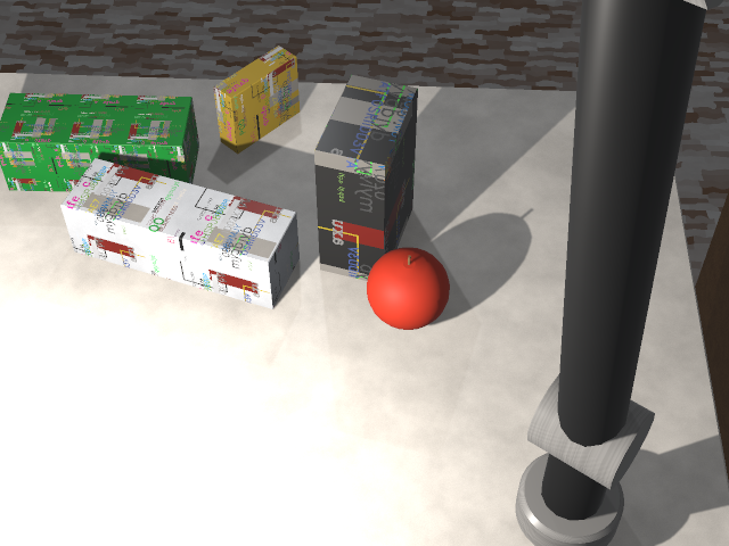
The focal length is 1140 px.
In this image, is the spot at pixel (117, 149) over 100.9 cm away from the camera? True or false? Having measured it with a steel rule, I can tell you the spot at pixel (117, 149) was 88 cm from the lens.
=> false
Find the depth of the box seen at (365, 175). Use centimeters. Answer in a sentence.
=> In camera coordinates, the box seen at (365, 175) has a depth of 77.2 cm.
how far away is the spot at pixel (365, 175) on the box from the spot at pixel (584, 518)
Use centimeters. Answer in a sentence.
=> A string stretched from the spot at pixel (365, 175) on the box to the spot at pixel (584, 518) would measure 26.5 cm.
